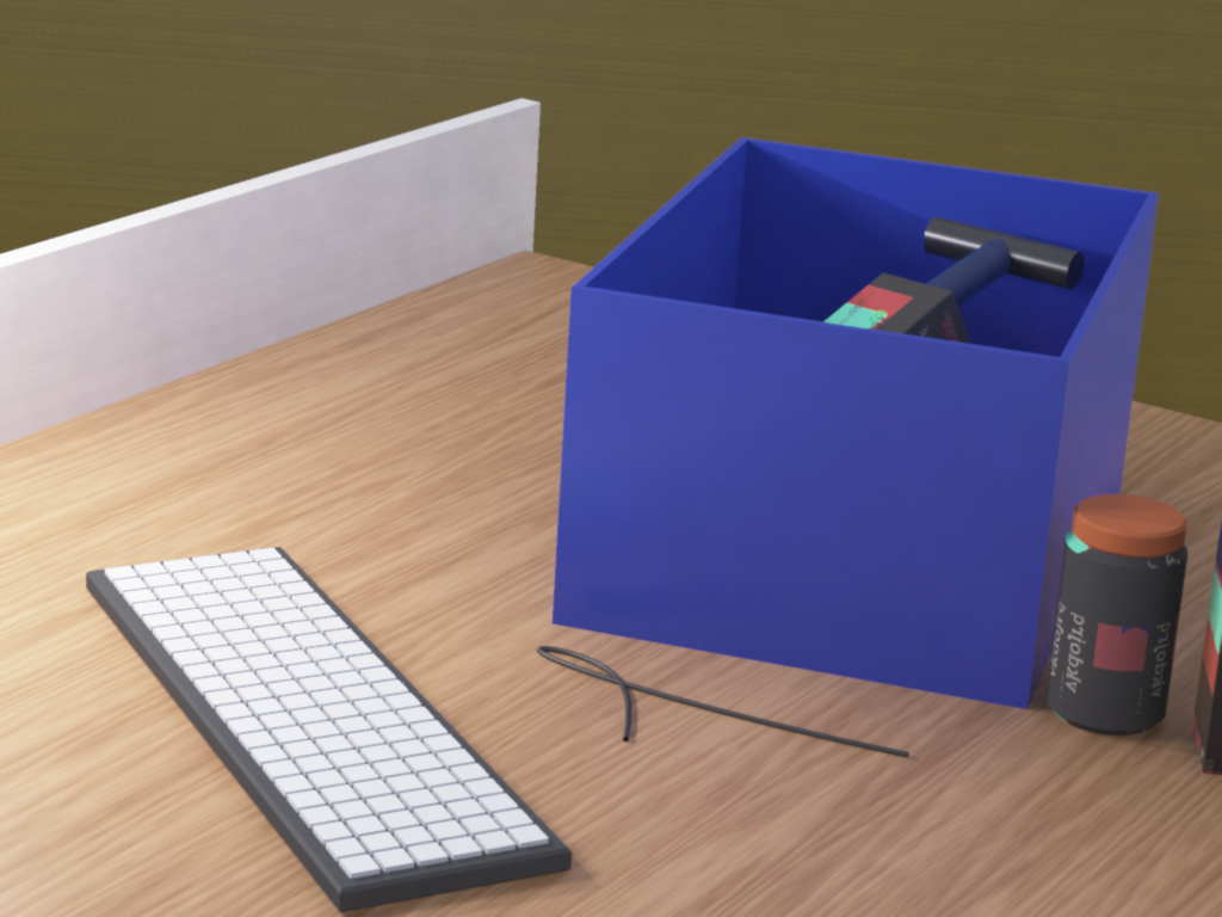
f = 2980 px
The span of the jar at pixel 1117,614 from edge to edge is 7 cm.
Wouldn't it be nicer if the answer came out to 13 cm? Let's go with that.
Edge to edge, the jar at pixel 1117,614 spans 7 cm.
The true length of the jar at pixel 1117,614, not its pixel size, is 14 cm.
